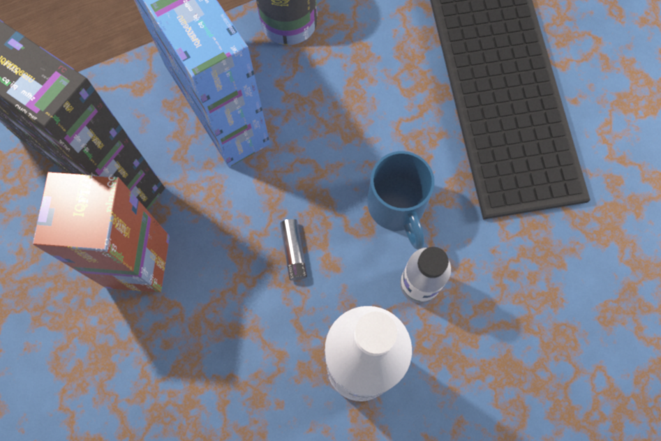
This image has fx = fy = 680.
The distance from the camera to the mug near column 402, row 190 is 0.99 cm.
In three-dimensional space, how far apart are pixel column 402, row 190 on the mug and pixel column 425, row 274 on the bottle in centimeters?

They're about 16.6 cm apart.

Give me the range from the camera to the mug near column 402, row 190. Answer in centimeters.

About 82.9 cm, going by the photo. Is 0.99 cm a typo?

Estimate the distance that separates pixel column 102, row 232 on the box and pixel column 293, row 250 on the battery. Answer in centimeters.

Estimated: 24.5 cm.

